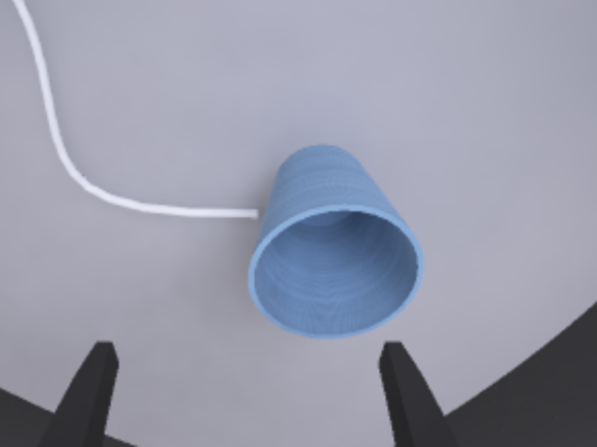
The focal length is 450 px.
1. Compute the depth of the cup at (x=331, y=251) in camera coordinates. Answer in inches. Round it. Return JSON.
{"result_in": 11}
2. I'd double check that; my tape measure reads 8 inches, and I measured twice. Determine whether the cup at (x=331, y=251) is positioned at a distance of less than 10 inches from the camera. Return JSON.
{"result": true}
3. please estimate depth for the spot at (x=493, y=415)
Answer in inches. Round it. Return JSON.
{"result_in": 54}
